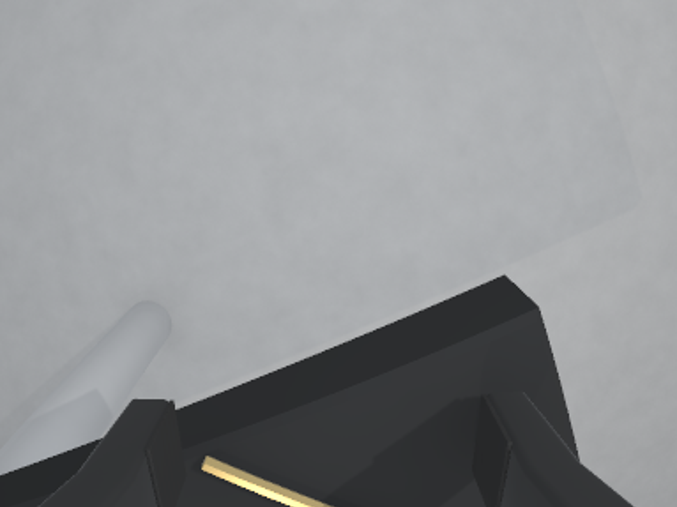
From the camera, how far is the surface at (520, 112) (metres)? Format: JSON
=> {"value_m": 0.909}
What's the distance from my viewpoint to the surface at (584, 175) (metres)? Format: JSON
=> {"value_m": 0.937}
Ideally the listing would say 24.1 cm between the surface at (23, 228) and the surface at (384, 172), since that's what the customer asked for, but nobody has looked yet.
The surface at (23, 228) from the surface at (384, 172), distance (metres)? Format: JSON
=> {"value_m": 0.693}
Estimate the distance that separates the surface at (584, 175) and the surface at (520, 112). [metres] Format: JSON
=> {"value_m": 0.171}
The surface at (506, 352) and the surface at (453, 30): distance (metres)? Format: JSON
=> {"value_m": 0.875}
